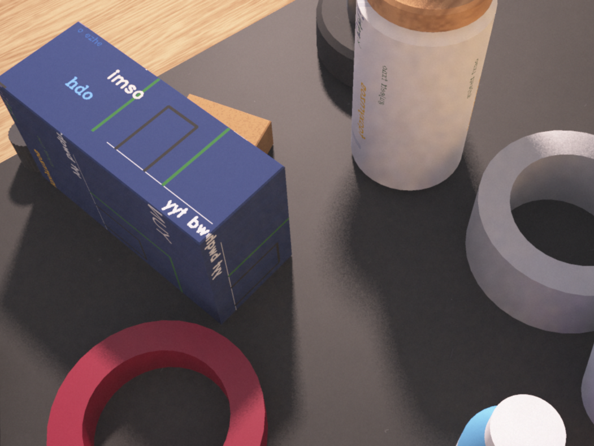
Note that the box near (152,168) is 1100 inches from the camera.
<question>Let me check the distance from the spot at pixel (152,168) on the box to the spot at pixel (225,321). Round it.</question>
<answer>4 inches</answer>
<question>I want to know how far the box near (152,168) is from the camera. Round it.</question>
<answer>I think there's been a mix-up: it looks like 16 inches, not 1100 inches.</answer>
